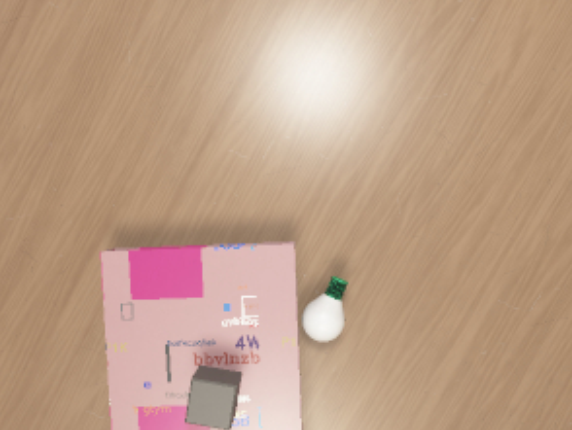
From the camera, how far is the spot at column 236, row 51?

410 mm.

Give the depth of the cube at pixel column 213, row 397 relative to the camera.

358 mm.

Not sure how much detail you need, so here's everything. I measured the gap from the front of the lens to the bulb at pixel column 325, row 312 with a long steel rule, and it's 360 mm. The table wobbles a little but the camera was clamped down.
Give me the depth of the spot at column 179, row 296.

365 mm.

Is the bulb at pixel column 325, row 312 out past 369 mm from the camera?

No.

